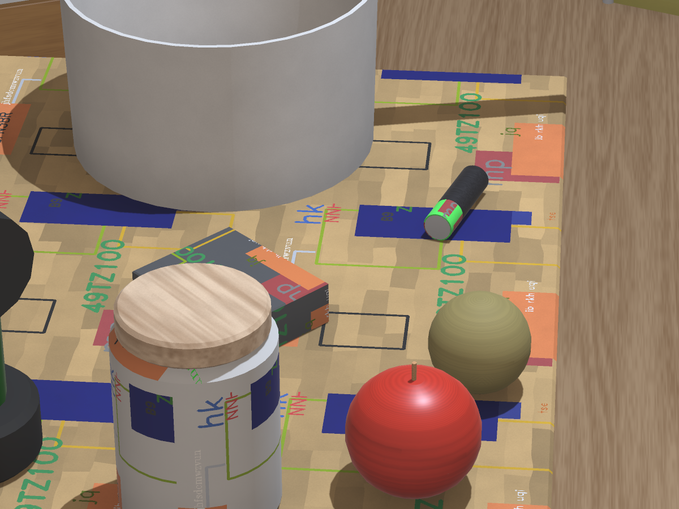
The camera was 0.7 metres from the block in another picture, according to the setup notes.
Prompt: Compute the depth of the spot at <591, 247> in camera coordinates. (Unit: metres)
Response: Roughly 2.78 metres.

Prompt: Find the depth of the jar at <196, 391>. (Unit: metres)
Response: 1.27 metres from the camera.

